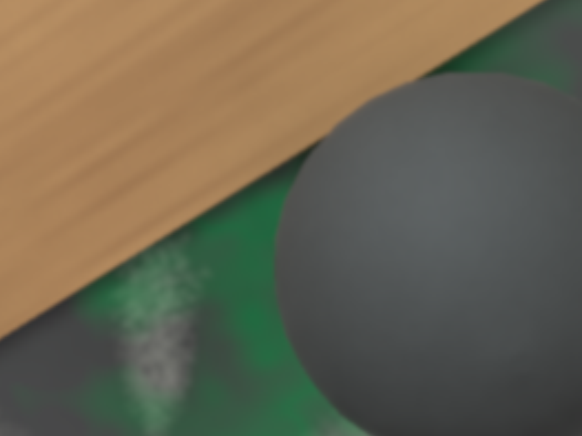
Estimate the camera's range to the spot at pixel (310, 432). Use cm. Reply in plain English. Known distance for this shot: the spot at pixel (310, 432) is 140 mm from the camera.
The depth is 14 centimetres.
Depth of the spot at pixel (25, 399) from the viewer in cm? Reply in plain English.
The camera is 13.6 centimetres from the spot at pixel (25, 399).
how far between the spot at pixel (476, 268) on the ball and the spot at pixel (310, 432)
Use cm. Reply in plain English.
It comes to 6.2 centimetres.
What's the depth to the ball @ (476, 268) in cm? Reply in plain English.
The camera is 8.6 centimetres from the ball @ (476, 268).
